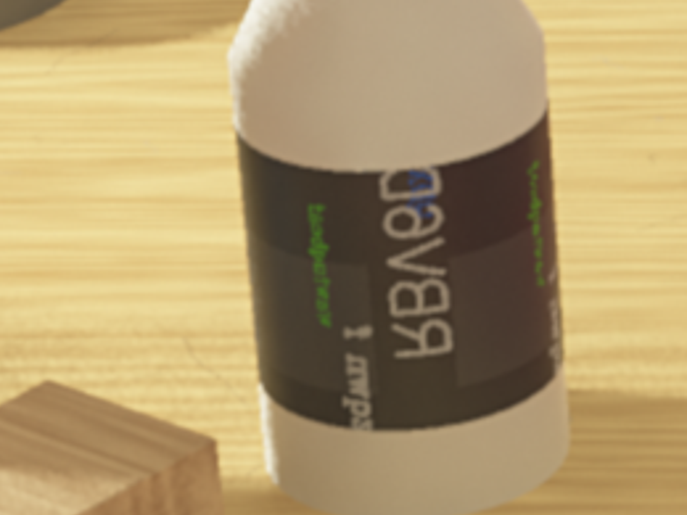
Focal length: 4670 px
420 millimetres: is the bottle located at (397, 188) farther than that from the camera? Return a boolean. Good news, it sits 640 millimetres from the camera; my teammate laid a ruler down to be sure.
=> true
